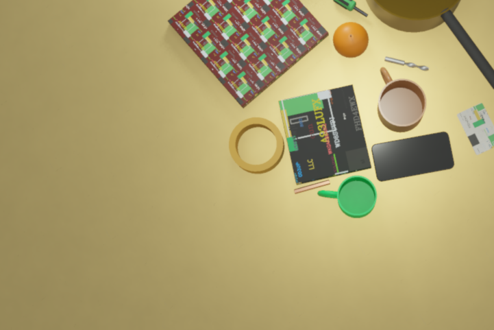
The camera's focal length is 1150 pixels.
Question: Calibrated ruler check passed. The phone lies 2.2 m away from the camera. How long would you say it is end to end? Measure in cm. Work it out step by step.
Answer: Depth ~ 220.0 cm, as given
Edge pixels: (374, 163), (451, 149)
Span in the image = sqrt((451 - 374)**2 + (163 - 149)**2) = 78 px
Actual span = depth * span in the image / focal length = 220.0 * 78 / 1150 = 14.9 cm
